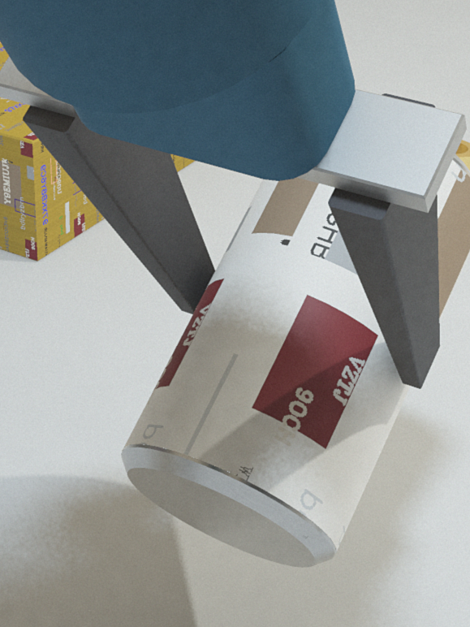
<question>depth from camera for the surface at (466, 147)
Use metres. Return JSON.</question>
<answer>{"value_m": 0.706}</answer>
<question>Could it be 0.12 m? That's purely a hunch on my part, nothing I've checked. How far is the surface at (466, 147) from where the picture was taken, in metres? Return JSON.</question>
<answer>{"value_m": 0.706}</answer>
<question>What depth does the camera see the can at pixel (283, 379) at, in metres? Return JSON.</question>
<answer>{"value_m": 0.348}</answer>
